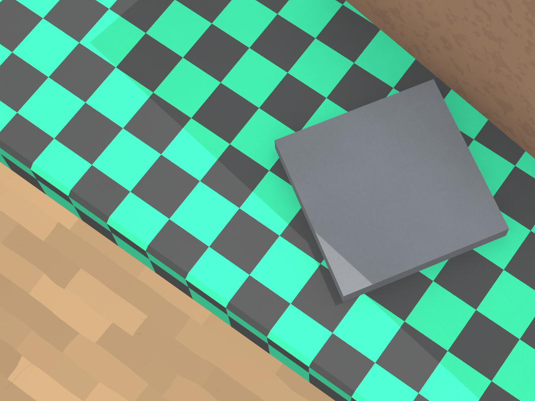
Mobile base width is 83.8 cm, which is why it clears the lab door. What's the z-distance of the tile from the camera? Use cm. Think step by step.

Real size ≈ 6.3 cm
Edge pixels: (307, 221), (471, 154)
Size in the image = sqrt((471 - 307)^2 + (221 - 154)^2) = 177 px
Focal length ≈ 1160 px
Depth = focal length * real size / size in the image = 1160 * 6.3 / 177 = 41.3 cm
